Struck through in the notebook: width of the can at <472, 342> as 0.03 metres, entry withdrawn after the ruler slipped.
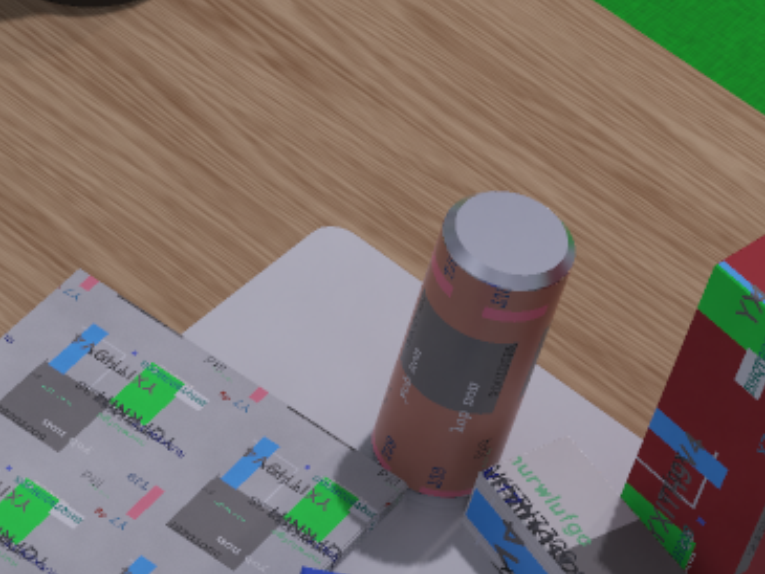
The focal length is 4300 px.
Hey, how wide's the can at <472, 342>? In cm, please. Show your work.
Distance from the camera ≈ 170.1 cm
Endpoints: (410, 323), (533, 366)
Apparent size = √((533 − 410)² + (366 − 323)²) = 130 px
Real size = distance from the camera × apparent size / focal length = 170.1 × 130 / 4300 = 5.1 cm
